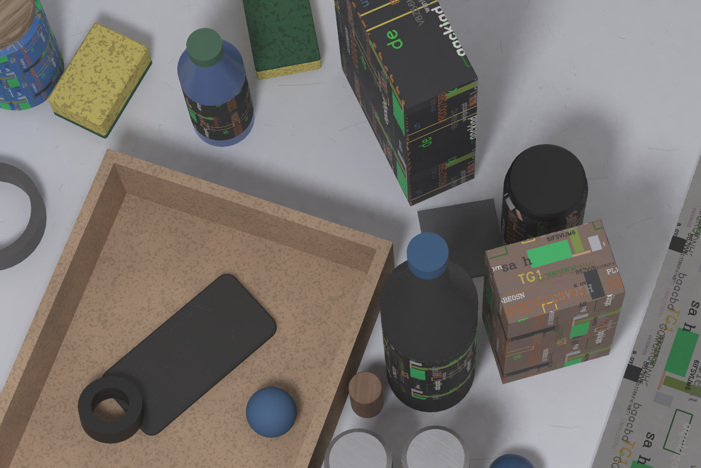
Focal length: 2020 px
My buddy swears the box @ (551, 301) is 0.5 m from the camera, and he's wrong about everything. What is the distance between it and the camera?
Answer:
Around 1.6 m
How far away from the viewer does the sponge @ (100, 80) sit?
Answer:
Around 1.8 m
